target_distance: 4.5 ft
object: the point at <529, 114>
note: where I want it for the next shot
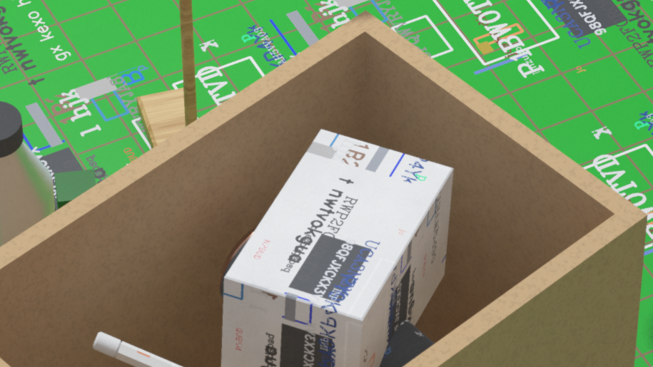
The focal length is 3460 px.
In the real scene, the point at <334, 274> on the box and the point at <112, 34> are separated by 1.6 ft, point to point.
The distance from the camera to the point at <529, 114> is 6.7 ft.
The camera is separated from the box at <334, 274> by 5.4 ft.
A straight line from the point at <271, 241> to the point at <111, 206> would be 0.3 ft long.
